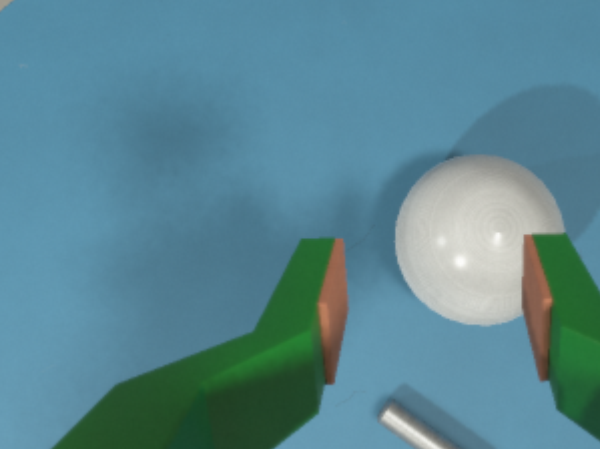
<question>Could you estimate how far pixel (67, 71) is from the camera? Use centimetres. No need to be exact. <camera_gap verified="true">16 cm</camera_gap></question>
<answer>16 cm</answer>
